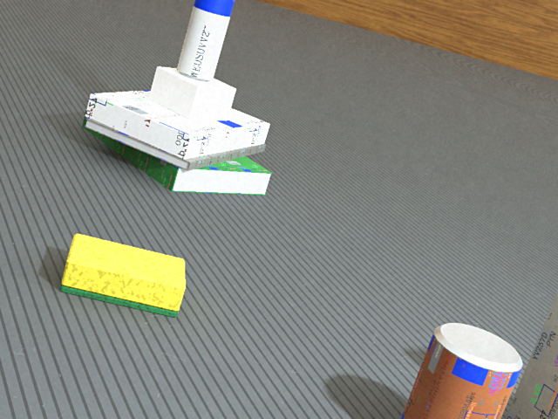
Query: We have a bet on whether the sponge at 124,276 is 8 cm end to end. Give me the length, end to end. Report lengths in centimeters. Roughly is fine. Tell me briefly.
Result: Along its longest axis, the sponge at 124,276 measures 11 cm.
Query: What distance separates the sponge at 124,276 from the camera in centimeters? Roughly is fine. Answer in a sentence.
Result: Along the camera's viewing axis, the sponge at 124,276 is 89 cm out.
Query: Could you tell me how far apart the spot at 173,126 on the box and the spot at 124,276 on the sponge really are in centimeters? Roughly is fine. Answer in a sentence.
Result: In the real scene, the spot at 173,126 on the box and the spot at 124,276 on the sponge are separated by 42 cm, point to point.
